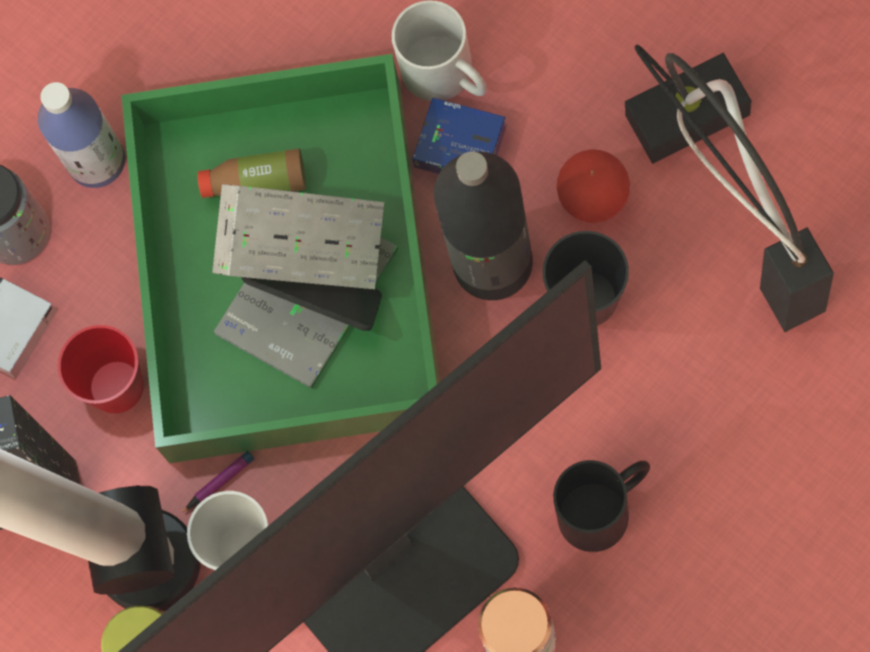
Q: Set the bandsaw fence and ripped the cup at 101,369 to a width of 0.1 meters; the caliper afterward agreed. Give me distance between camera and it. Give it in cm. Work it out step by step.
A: Real size = 10.0 cm (as stated)
Edge pixels: (62, 348), (144, 384)
Size in the image = sqrt((144 - 62)^2 + (384 - 348)^2) = 90 px
Focal length: about 2500 px
Depth = focal length * real size / size in the image = 2500 * 10.0 / 90 = 277.8 cm
